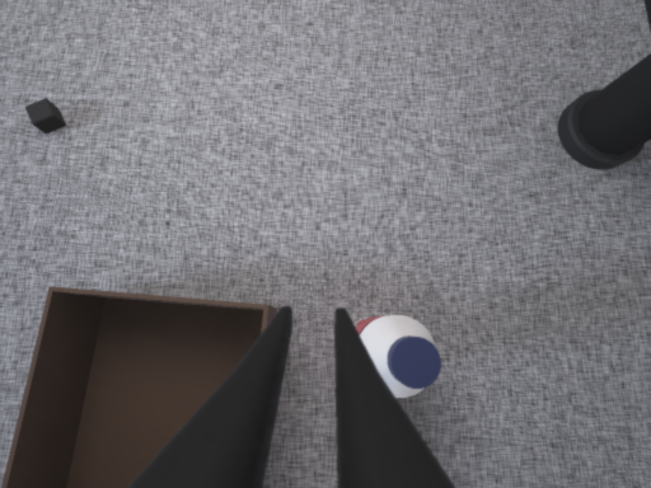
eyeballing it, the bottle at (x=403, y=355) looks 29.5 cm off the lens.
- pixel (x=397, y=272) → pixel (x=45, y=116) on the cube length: 39.5 cm
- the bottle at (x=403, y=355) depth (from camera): 22.1 cm
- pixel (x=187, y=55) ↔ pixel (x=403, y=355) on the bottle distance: 40.6 cm
